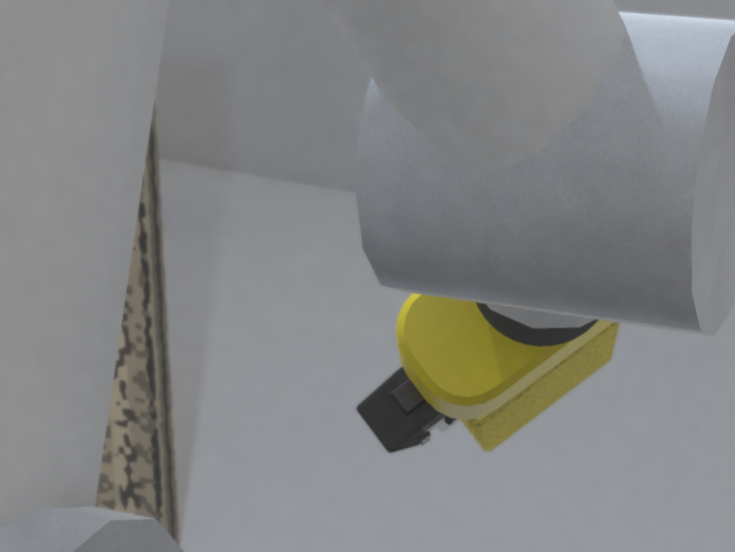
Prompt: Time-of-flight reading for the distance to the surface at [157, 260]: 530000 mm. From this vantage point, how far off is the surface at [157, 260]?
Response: That 530000 mm doesn't fit this picture. I'd estimate 2485 mm.

